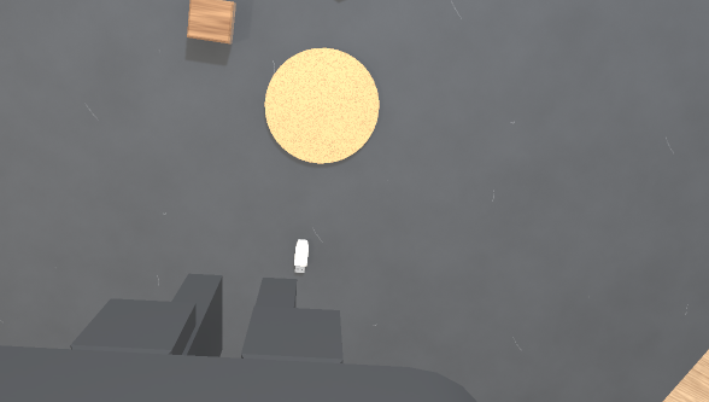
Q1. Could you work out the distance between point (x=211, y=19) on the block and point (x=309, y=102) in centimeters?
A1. 9.5 cm

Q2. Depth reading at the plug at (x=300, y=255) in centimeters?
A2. 47.6 cm, roughly.

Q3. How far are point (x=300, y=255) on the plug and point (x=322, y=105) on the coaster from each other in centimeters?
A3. Looks like 12.6 cm.

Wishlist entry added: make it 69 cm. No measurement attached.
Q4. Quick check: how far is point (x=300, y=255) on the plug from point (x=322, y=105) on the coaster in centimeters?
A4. They're about 12.6 cm apart.

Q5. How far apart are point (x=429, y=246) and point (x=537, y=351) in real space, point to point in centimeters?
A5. About 14.4 cm apart.

